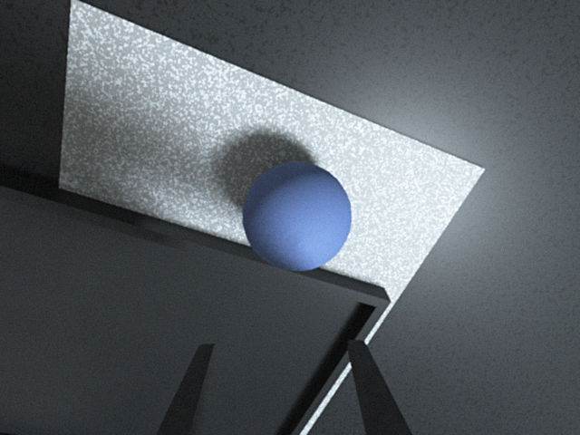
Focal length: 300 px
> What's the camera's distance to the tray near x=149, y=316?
approximately 21.8 cm
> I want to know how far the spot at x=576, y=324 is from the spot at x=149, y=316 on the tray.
approximately 34.2 cm
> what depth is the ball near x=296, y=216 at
approximately 13.2 cm
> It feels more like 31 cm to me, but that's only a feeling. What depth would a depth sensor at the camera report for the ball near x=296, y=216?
approximately 13.2 cm
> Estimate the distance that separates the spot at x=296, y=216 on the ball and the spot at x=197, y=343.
approximately 15.7 cm
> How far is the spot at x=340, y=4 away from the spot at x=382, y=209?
approximately 11.4 cm
